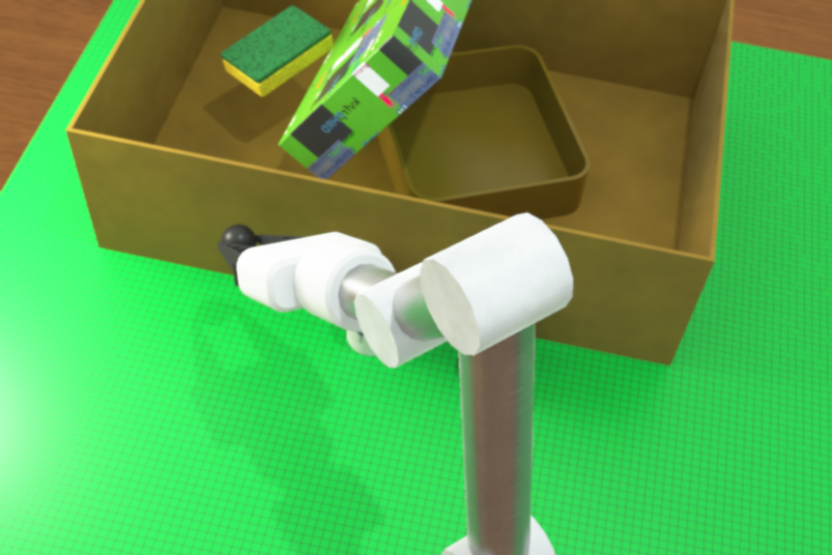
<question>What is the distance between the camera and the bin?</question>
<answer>Somewhere near 1296 mm.</answer>
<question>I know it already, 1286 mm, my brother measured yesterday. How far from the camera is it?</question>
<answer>The answer is 1286 mm.</answer>
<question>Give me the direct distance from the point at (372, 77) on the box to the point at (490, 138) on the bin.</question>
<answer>I get 301 mm.</answer>
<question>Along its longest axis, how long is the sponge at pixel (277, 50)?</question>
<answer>It's 106 mm long.</answer>
